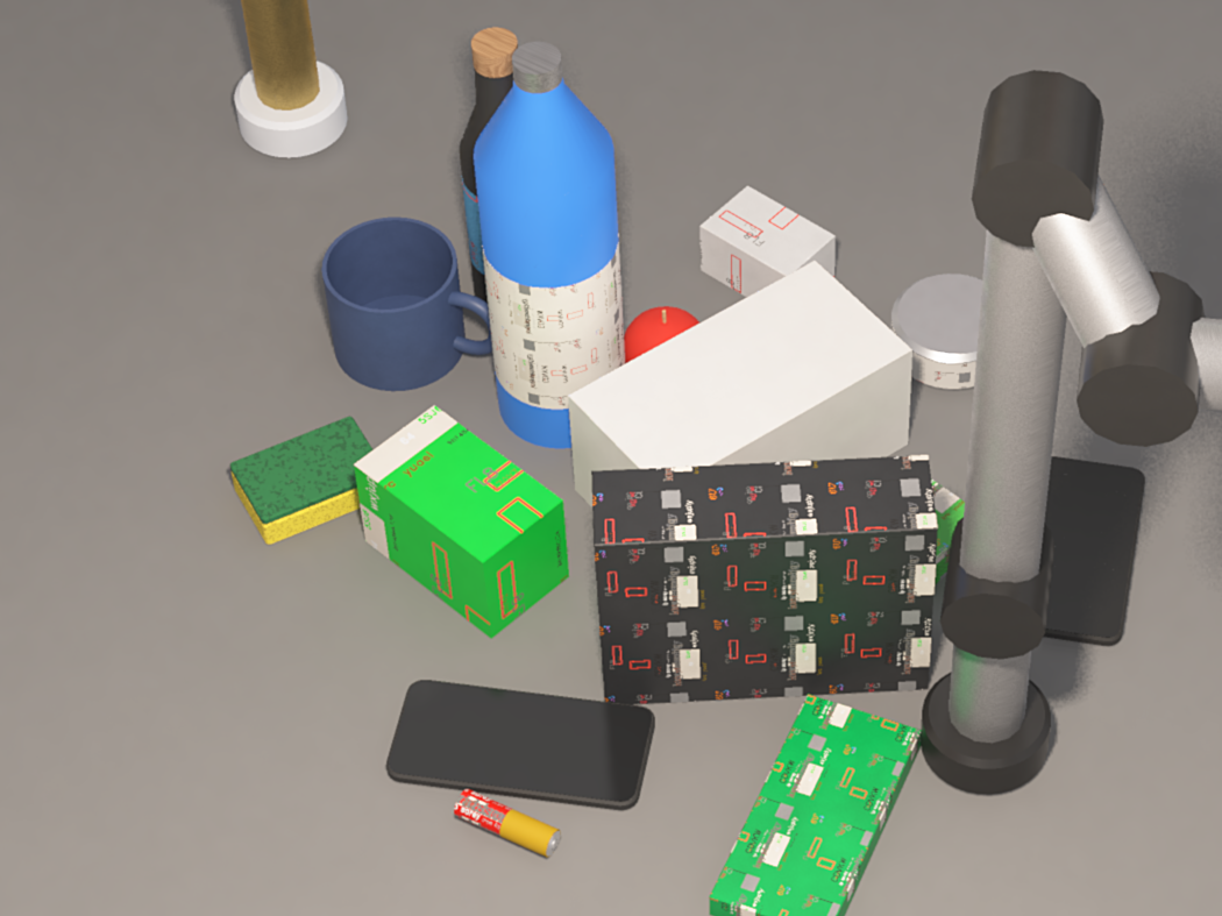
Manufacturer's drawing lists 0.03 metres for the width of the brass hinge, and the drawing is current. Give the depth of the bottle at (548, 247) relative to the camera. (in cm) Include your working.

Real size: about 8.6 cm
Opposite edges: (483, 248), (618, 241)
Size in pixels = sqrt((618 - 483)^2 + (248 - 241)^2) = 135 px
Focal length: about 3100 px
Distance = focal length * real size / size in pixels = 3100 * 8.6 / 135 = 197.5 cm
